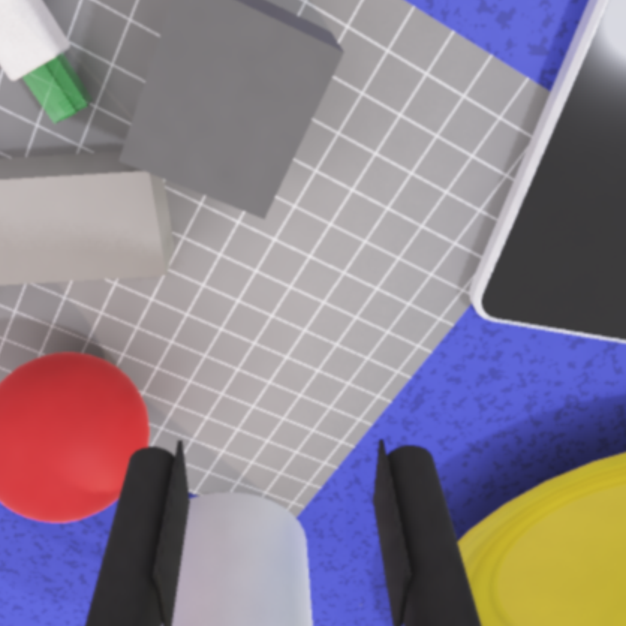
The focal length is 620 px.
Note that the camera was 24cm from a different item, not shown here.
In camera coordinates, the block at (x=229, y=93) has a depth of 15cm.
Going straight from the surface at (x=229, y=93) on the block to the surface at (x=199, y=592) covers 18cm.
